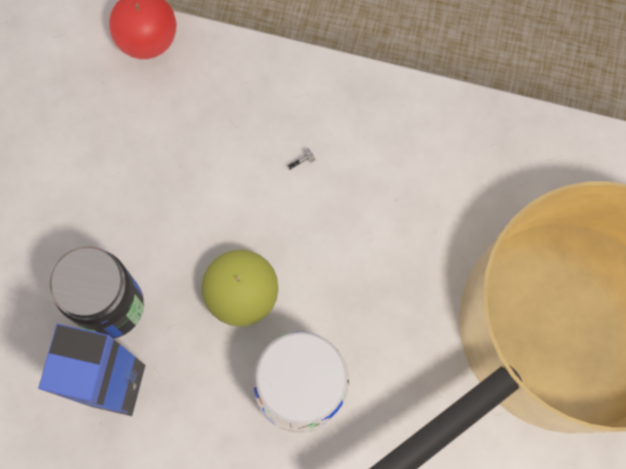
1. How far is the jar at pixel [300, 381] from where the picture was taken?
711 millimetres.
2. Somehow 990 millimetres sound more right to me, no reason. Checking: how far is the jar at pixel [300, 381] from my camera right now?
711 millimetres.
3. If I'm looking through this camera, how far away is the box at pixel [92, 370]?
632 millimetres.
